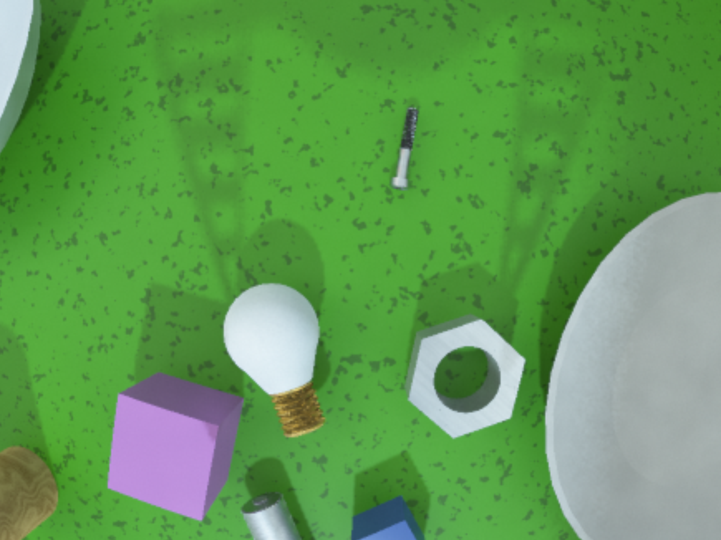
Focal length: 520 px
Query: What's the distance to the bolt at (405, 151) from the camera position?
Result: Roughly 19.3 cm
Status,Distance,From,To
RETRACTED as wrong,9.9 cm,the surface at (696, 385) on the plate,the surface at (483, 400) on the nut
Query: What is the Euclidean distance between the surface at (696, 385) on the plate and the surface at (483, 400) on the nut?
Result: Roughly 10.3 cm
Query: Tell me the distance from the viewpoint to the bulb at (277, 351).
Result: Roughly 16.8 cm
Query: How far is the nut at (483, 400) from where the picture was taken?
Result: Roughly 18.7 cm
